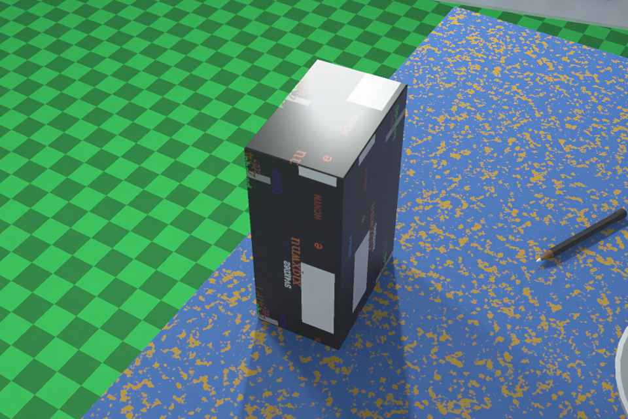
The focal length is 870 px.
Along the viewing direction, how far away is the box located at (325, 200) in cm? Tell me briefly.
Somewhere near 50 cm.

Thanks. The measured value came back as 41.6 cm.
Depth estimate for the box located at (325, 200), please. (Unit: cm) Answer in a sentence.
That's 41.6 cm.

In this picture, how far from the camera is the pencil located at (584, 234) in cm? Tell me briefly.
54.9 cm.

